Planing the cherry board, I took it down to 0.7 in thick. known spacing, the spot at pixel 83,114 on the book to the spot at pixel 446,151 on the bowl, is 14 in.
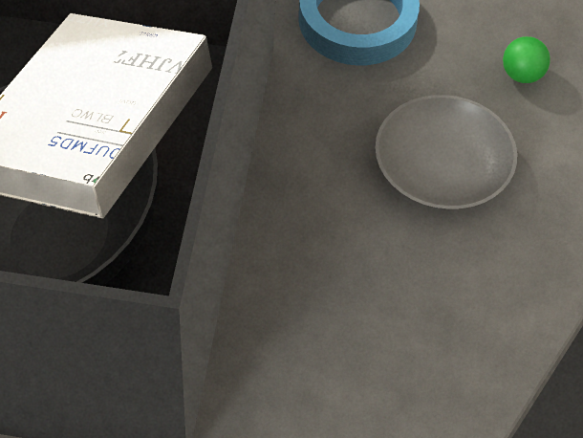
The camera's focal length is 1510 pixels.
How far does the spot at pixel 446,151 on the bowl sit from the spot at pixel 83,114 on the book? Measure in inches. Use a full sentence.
Going straight from the spot at pixel 83,114 on the book to the spot at pixel 446,151 on the bowl covers 14 in.
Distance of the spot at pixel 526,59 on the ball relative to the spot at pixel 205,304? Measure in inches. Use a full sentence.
The distance from the spot at pixel 526,59 on the ball to the spot at pixel 205,304 is 16.4 in.
